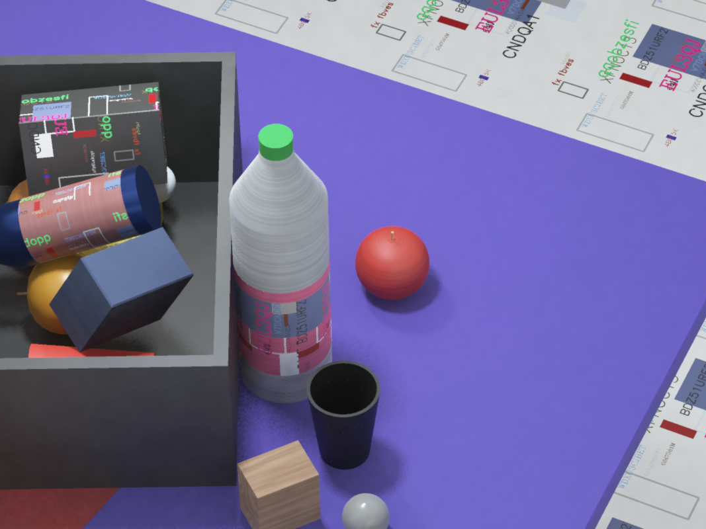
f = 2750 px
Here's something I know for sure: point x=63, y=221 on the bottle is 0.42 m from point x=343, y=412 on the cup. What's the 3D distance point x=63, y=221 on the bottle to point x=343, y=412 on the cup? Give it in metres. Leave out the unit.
0.42
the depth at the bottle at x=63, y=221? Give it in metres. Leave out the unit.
3.41
